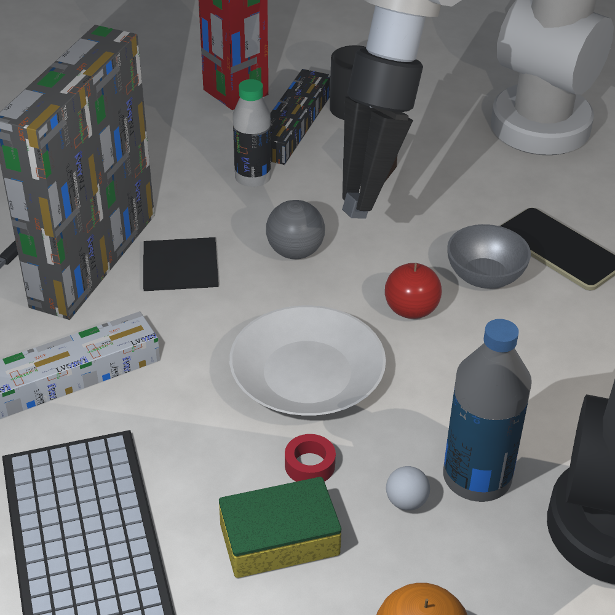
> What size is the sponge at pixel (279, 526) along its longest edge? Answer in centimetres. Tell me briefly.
Somewhere around 10.7 centimeters.
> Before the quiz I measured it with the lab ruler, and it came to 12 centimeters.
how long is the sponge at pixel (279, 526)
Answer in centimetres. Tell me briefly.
12 centimeters end to end.
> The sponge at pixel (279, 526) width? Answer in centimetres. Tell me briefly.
8.5 centimeters
